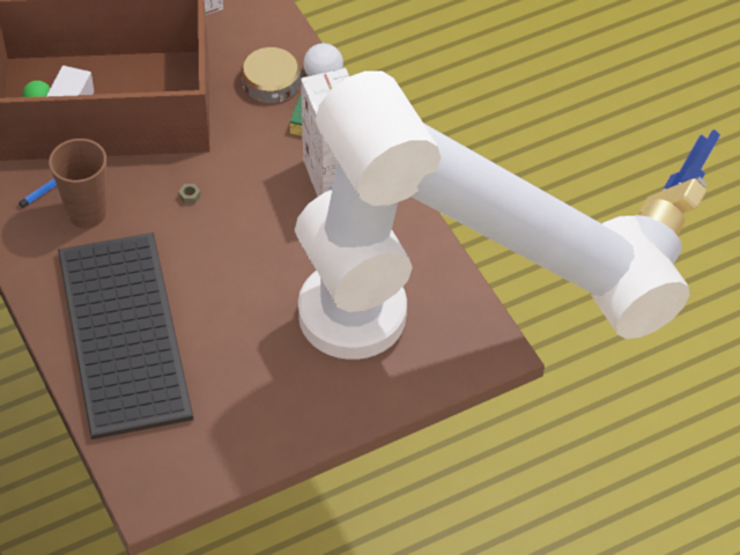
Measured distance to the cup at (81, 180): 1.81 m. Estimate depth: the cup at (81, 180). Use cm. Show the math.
Depth ≈ 181.0 cm (as stated)
Answer: 181.0 cm
